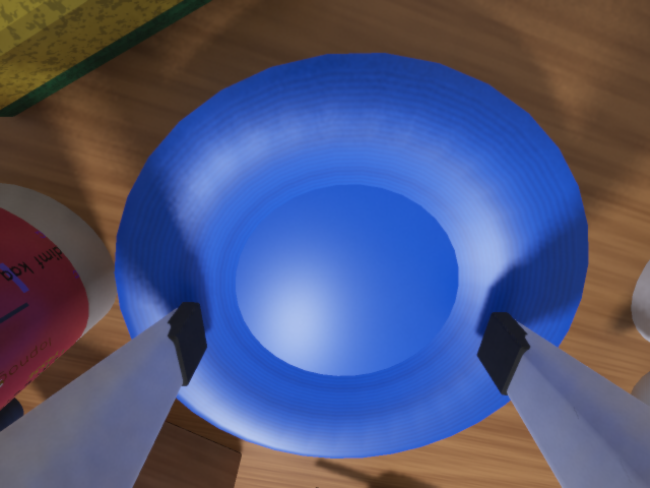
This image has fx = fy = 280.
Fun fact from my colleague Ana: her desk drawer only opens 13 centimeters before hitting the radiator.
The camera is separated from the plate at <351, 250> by 10.1 centimeters.
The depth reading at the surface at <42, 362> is 8.4 centimeters.
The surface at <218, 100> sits 6.9 centimeters from the camera.
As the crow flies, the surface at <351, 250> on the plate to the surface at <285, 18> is 7.1 centimeters.
